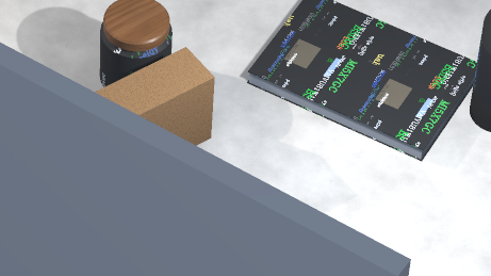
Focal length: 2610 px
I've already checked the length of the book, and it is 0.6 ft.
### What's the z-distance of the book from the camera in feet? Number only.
7.9

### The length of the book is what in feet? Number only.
0.6

